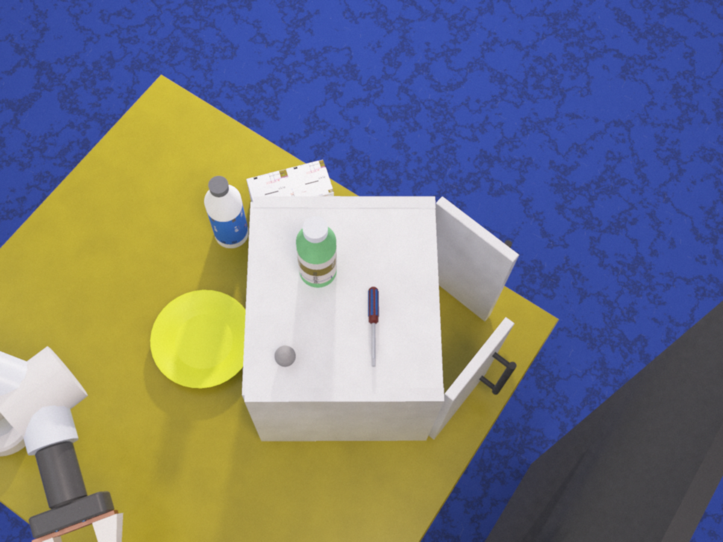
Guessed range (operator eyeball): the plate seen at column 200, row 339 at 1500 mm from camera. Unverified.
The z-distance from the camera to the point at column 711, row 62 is 2712 mm.
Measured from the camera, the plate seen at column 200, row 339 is 1385 mm away.
